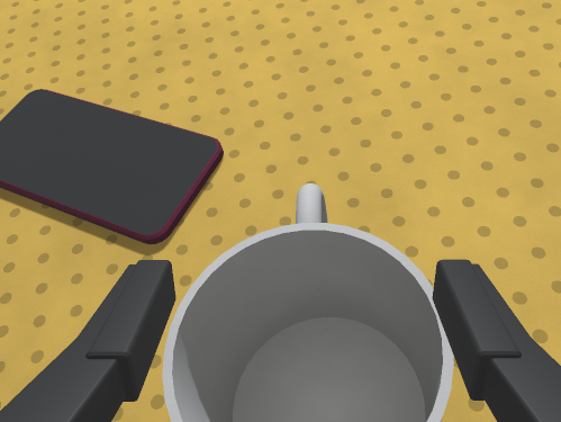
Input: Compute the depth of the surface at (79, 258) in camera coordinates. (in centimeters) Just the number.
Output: 28.7
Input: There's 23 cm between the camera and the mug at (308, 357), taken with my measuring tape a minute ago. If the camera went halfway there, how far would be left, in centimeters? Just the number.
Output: 11.5
